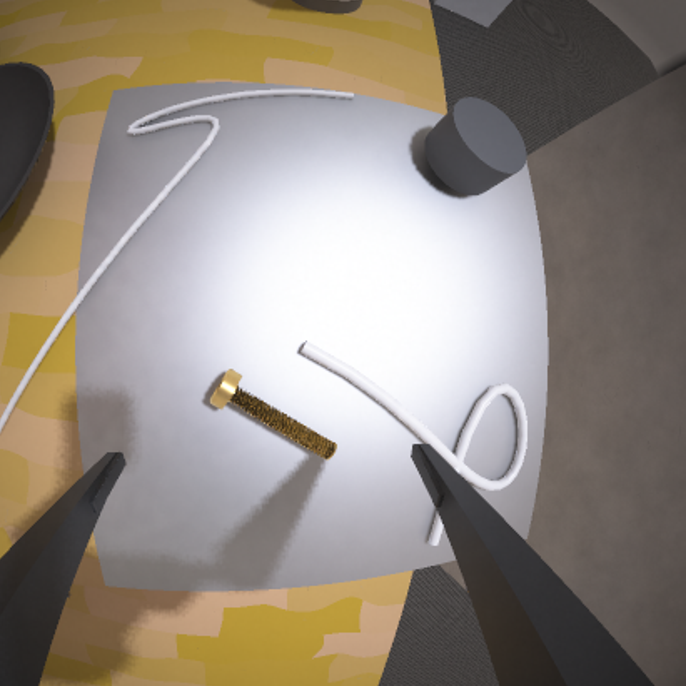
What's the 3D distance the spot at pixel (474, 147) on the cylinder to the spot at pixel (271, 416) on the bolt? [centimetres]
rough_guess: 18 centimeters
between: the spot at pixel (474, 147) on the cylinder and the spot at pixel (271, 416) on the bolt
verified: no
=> Somewhere around 18.1 centimeters.
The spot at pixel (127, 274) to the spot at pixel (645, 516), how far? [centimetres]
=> Roughly 53.7 centimeters in a straight line.
